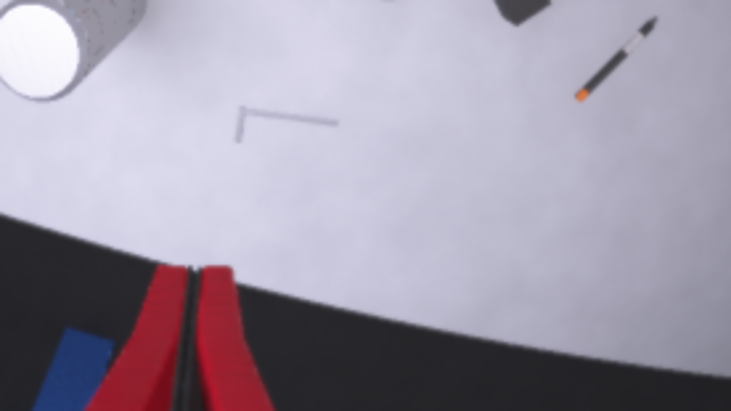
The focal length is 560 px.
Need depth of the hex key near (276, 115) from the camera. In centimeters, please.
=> The hex key near (276, 115) is at a depth of 38.2 centimetres.
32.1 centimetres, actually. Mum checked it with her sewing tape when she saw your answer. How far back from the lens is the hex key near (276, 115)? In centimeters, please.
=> The range from the camera to the hex key near (276, 115) is 32.1 centimetres.
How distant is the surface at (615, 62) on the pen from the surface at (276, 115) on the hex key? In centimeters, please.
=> Going straight from the surface at (276, 115) on the hex key to the surface at (615, 62) on the pen covers 22.1 centimetres.
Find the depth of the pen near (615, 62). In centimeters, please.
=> The pen near (615, 62) has a depth from the camera of 33.2 centimetres.
